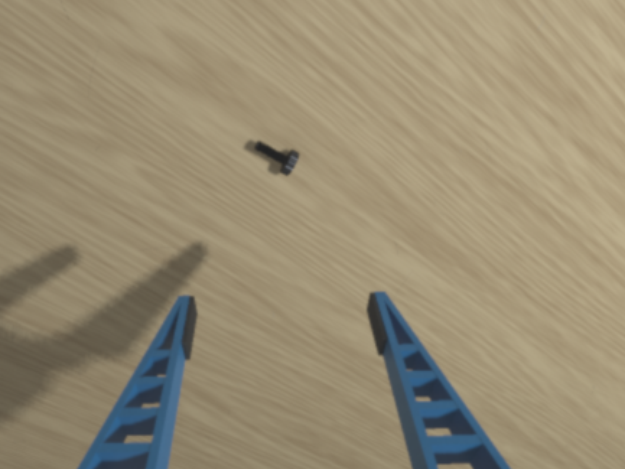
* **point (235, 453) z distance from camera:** 34.3 cm
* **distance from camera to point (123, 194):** 23.1 cm
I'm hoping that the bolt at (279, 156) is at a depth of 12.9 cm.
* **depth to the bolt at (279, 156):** 22.4 cm
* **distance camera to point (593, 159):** 25.8 cm
